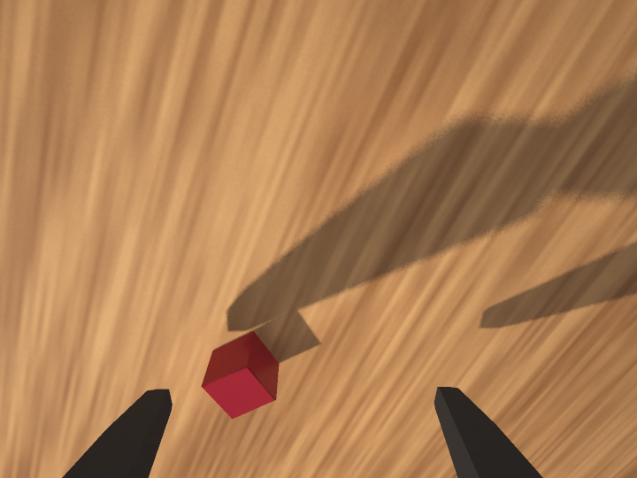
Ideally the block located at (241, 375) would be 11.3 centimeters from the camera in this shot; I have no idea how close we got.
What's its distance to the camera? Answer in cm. around 13.2 cm
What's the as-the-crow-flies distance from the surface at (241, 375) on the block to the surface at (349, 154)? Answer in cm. around 8.5 cm
